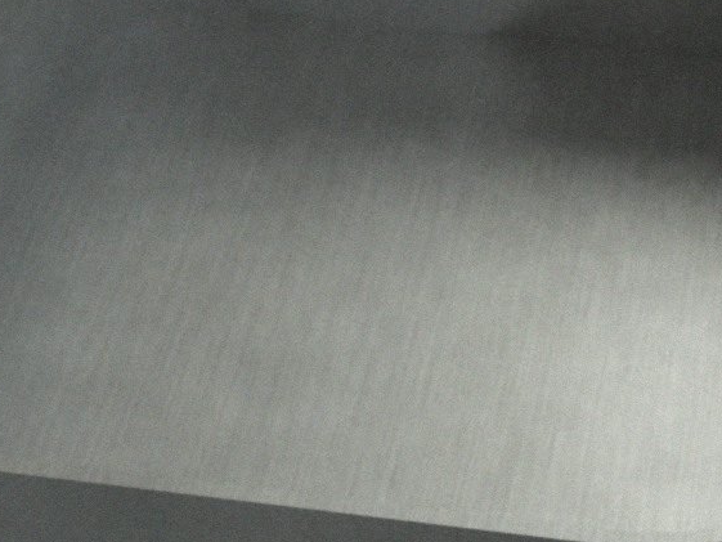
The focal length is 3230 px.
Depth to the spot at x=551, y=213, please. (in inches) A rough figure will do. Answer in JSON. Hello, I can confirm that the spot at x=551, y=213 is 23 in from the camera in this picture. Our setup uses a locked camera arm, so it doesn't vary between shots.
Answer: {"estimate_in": 23}
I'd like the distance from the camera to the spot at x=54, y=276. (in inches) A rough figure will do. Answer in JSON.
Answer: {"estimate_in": 22}
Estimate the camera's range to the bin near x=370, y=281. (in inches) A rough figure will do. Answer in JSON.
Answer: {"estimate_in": 22}
